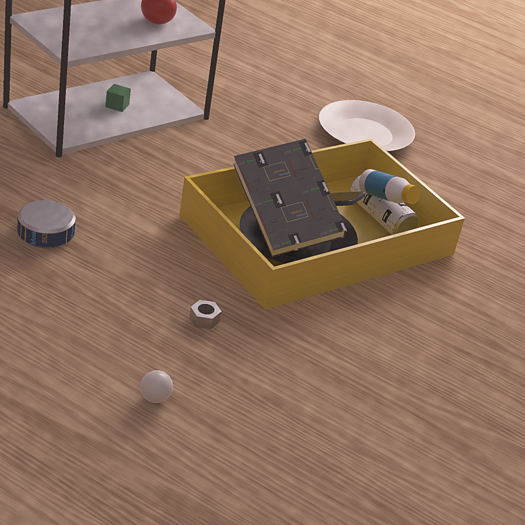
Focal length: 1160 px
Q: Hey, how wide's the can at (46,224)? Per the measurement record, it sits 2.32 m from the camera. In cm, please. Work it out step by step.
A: Distance from the camera ≈ 232.0 cm (from the question)
Edges: (17, 224), (74, 224)
Size in pixels = 74 - 17 = 57 px
Physical size = distance from the camera · size in pixels / focal length = 232.0 · 57 / 1160 = 11.4 cm
